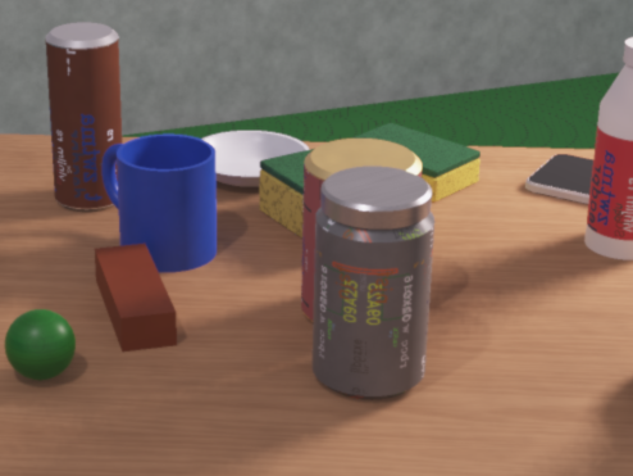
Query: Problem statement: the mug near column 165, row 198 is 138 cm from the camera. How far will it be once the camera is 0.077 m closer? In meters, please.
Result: 1.303 m.
